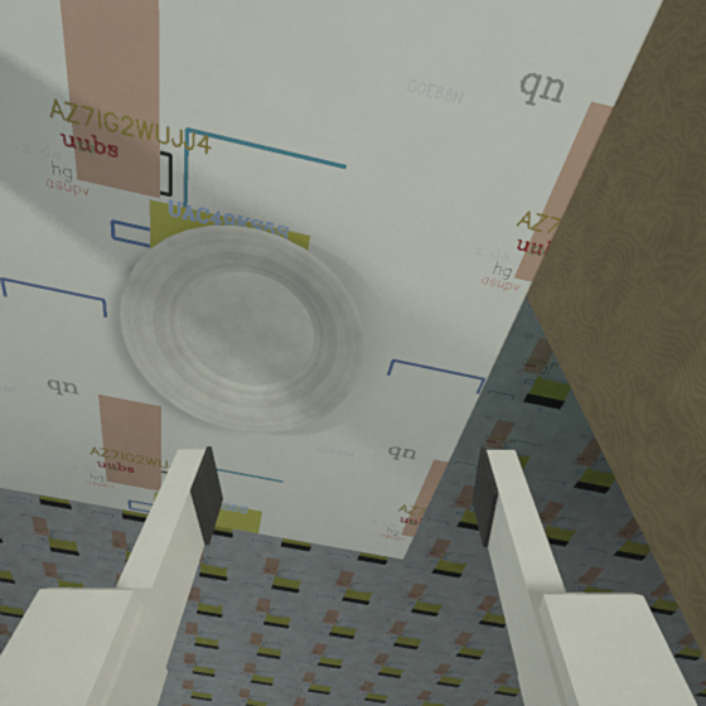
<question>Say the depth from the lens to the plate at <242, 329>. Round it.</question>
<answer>approximately 15 inches</answer>
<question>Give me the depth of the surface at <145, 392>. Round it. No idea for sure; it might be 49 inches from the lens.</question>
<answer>approximately 16 inches</answer>
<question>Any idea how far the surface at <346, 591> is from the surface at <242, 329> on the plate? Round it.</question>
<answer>approximately 74 inches</answer>
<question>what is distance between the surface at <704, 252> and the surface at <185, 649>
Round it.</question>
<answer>approximately 101 inches</answer>
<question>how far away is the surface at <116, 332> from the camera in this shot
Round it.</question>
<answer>approximately 15 inches</answer>
